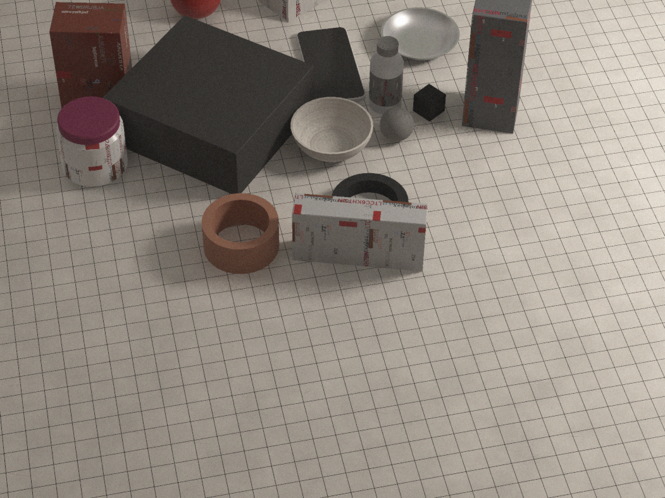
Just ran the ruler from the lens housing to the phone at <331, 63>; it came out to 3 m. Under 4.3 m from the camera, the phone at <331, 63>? yes
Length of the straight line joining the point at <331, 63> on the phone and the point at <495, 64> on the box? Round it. 0.4 m
